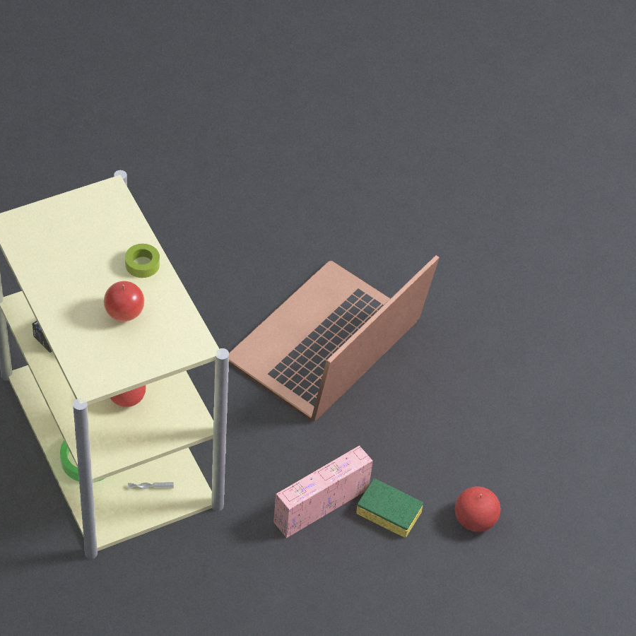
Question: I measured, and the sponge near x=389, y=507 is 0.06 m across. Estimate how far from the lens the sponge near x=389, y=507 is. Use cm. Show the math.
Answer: Physical span: about 6.0 cm, as given
Edges: (380, 525), (398, 490)
Span in pixels = sqrt((398 - 380)^2 + (525 - 490)^2) = 39 px
Focal length: about 1830 px
Distance = focal length * physical span / span in pixels = 1830 * 6.0 / 39 = 281.5 cm
